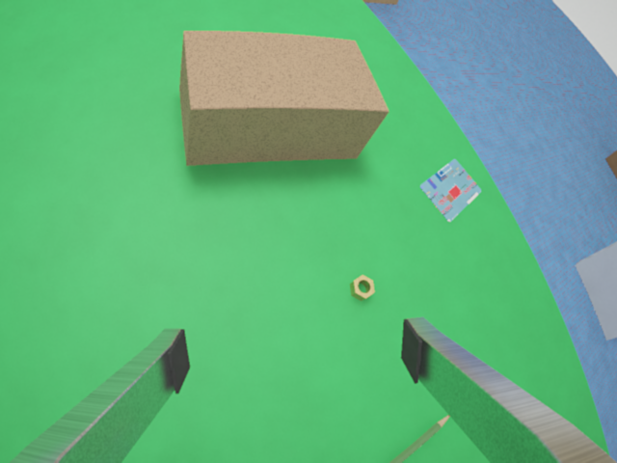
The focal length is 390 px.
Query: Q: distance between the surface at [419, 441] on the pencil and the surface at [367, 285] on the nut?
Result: Around 0.152 metres
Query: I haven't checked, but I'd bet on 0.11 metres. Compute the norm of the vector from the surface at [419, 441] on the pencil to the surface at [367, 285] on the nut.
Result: Around 0.152 metres
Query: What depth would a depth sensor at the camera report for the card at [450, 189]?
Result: Around 0.45 metres
